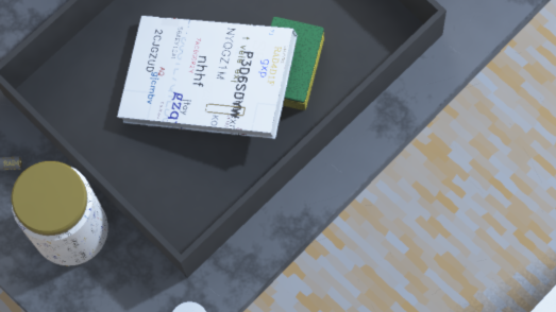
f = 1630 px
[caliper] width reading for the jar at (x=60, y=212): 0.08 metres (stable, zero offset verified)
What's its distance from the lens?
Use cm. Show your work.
True span = 8.0 cm (as stated)
Edge pixels: (24, 233), (92, 194)
Span in the image = sqrt((92 - 24)^2 + (233 - 194)^2) = 78 px
Distance from the camera = focal length * true span / span in the image = 1630 * 8.0 / 78 = 167.2 cm
